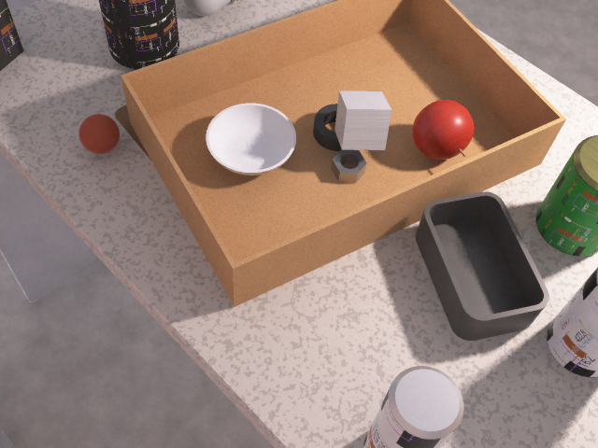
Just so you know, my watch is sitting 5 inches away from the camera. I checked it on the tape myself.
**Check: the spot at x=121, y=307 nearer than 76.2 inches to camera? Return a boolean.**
true

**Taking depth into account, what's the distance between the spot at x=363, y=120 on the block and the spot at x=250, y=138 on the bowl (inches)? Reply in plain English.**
It comes to 5.2 inches.

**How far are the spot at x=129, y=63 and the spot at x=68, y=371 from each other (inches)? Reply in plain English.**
Estimated: 33.8 inches.

